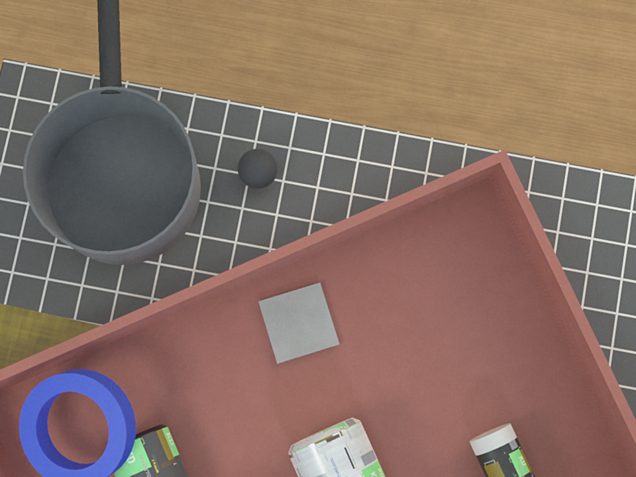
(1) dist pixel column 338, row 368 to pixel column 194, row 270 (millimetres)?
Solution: 185
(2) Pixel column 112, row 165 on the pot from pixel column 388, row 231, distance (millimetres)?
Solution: 304
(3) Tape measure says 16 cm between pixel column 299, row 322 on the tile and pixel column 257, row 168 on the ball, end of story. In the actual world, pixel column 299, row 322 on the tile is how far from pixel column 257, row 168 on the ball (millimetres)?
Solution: 160
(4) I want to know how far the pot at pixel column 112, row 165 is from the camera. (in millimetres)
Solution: 1123
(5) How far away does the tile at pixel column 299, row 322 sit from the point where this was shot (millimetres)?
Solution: 1096
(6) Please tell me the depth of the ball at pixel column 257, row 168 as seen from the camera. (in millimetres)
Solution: 1088
